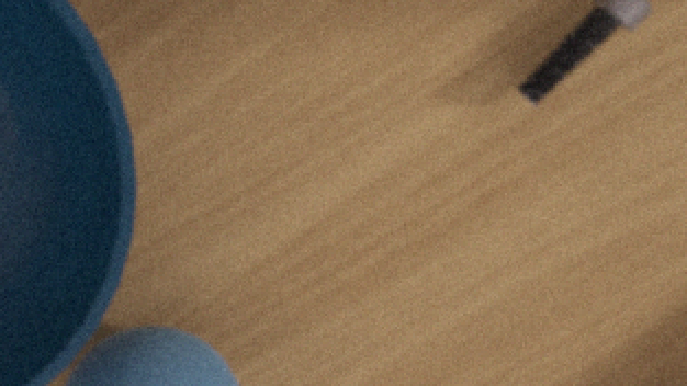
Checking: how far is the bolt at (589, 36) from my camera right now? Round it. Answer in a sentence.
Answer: It's roughly 10 inches from the lens.
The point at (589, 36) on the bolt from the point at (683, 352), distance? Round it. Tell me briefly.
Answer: Just about 4 inches.
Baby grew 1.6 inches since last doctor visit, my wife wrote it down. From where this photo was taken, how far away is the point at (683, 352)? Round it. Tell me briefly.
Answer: Close to 11 inches.
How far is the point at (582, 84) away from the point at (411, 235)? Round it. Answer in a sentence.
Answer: That's roughly 2 inches.
